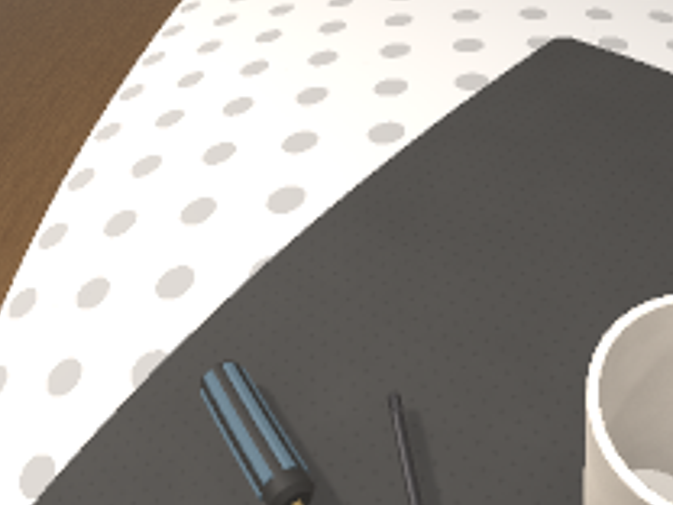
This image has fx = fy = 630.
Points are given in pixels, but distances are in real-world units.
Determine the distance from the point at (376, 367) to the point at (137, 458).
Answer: about 4.9 inches
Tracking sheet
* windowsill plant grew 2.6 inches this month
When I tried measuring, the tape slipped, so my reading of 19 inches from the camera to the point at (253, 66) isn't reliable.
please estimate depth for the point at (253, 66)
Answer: about 20.4 inches
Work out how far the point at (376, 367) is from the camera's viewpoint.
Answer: about 11.2 inches
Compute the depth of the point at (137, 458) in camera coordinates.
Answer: about 11 inches
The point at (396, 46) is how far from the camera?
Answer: about 19.5 inches
